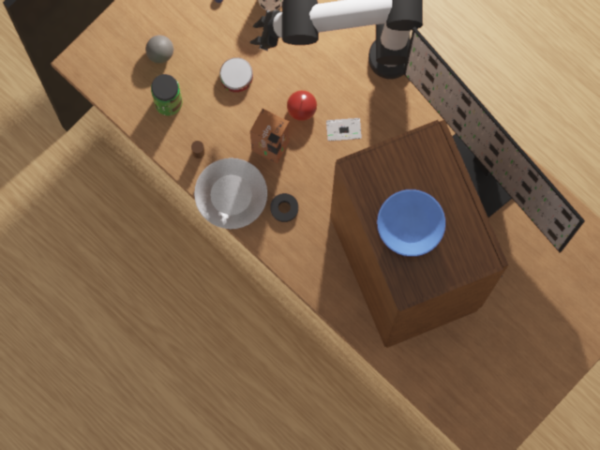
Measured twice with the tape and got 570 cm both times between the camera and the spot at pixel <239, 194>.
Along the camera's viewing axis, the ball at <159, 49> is 571 cm out.
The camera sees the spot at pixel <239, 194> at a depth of 570 cm.
